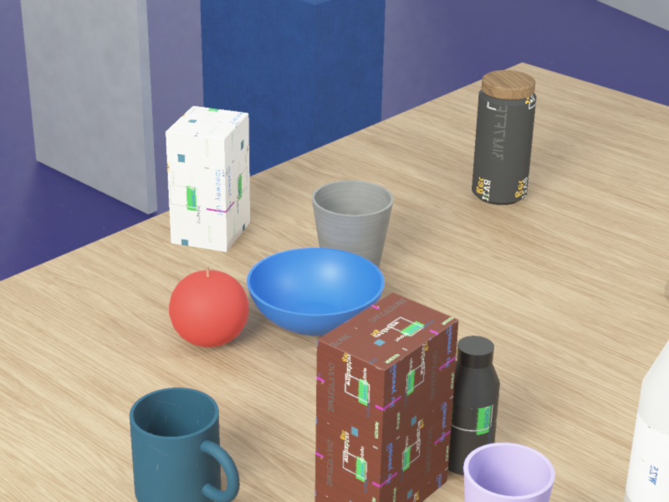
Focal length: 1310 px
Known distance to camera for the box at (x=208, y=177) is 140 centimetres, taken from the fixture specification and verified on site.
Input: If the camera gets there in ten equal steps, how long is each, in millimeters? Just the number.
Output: 140
